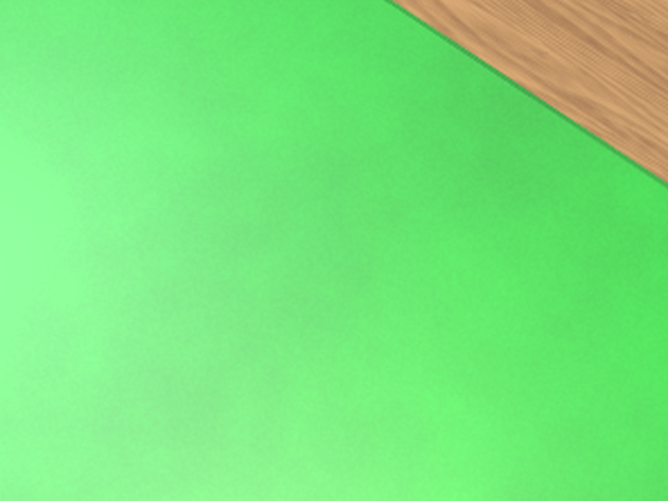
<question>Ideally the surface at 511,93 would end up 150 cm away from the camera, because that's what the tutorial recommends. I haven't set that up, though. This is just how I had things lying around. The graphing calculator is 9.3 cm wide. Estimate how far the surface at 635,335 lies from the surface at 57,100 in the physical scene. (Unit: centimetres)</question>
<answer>12.9</answer>
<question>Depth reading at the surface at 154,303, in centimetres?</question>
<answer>25.6</answer>
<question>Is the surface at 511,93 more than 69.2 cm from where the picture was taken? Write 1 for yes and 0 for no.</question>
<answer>0</answer>
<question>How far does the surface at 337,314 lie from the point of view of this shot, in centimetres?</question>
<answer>25.8</answer>
